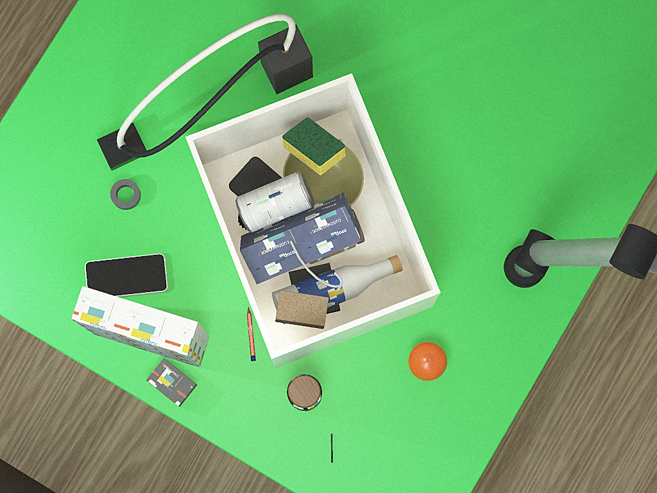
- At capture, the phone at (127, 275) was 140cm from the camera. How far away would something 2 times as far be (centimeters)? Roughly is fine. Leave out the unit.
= 280
